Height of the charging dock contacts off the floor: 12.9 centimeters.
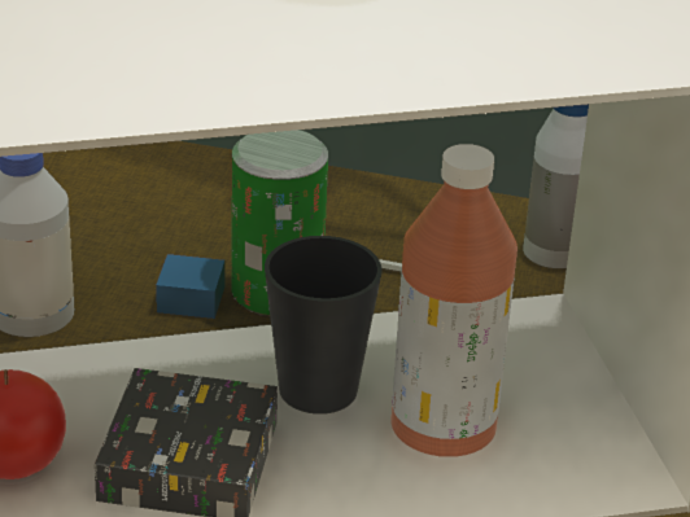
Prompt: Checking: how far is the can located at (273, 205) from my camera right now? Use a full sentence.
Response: The z-distance from the camera to the can located at (273, 205) is 122 centimeters.

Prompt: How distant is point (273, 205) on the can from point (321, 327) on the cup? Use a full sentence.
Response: The direct distance between point (321, 327) on the cup and point (273, 205) on the can works out to 12.5 centimeters.

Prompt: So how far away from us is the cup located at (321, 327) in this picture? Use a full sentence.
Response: The cup located at (321, 327) has a depth from the camera of 113 centimeters.

